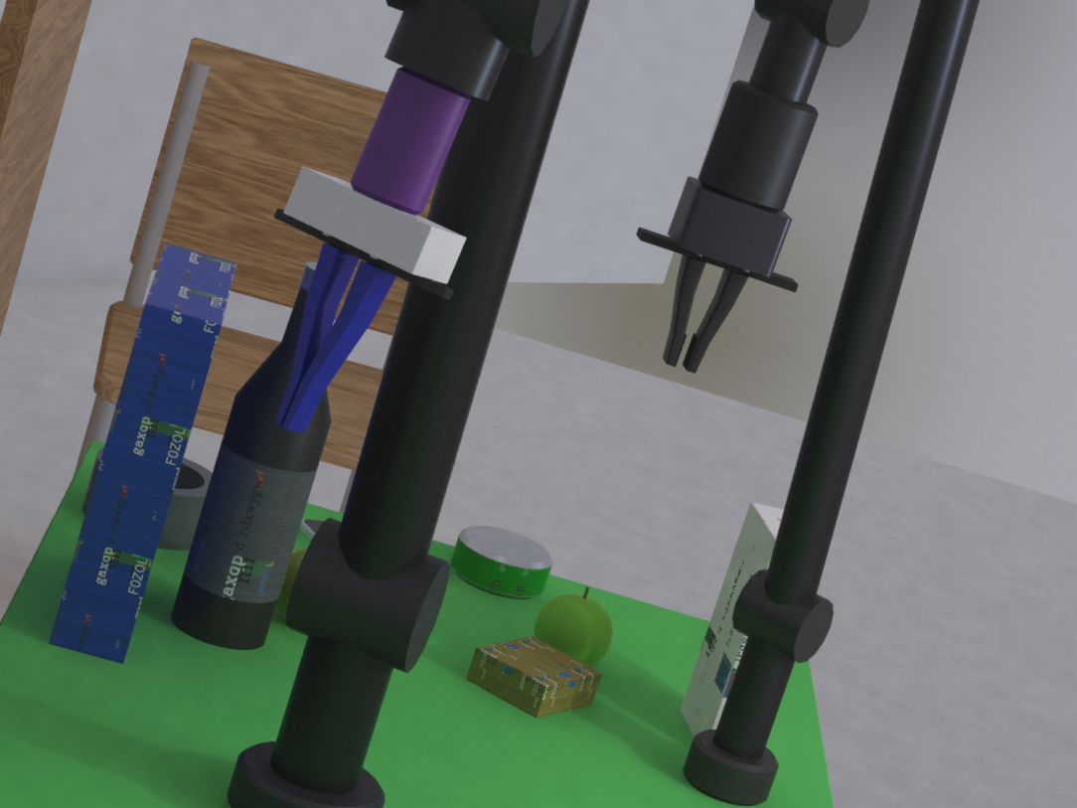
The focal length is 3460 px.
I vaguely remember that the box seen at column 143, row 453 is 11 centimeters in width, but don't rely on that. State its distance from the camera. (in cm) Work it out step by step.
Real size: about 5.6 cm
Edges: (105, 442), (179, 464)
Size in the image = sqrt((179 - 105)^2 + (464 - 442)^2) = 77 px
Distance = focal length * real size / size in the image = 3460 * 5.6 / 77 = 251.6 cm
